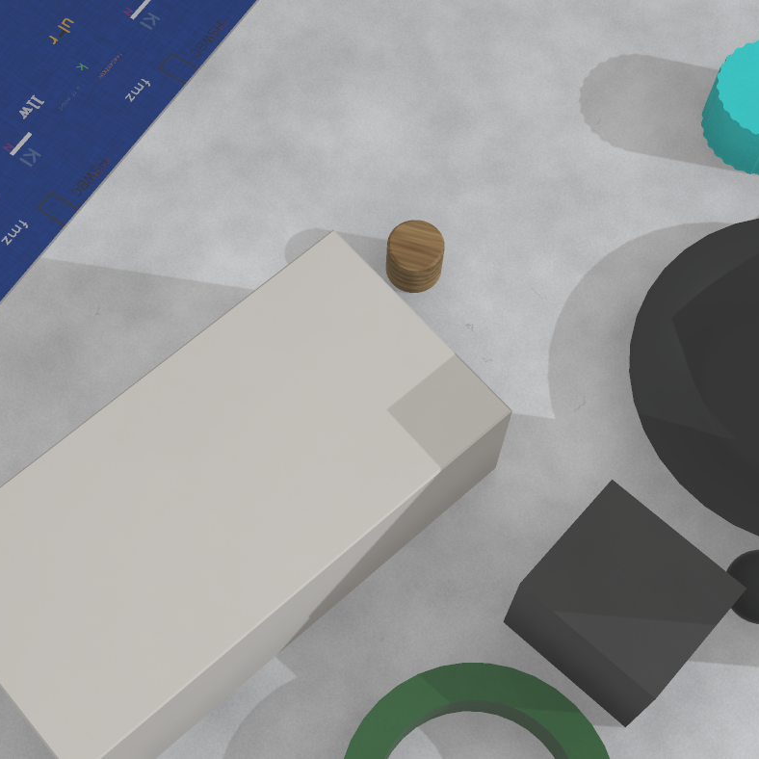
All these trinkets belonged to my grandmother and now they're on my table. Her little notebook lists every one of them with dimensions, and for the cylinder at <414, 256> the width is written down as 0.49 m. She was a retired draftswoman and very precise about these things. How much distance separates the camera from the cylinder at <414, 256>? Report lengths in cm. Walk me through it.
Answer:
0.49 m can't be right, so I'll go by the picture.
Real span ~ 2.4 cm
Opposite edges: (386, 253), (442, 258)
Apparent span = sqrt((442 - 386)**2 + (258 - 253)**2) = 56 px
Focal length ~ 1490 px
Depth = focal length * real span / apparent span = 1490 * 2.4 / 56 = 63.9 cm
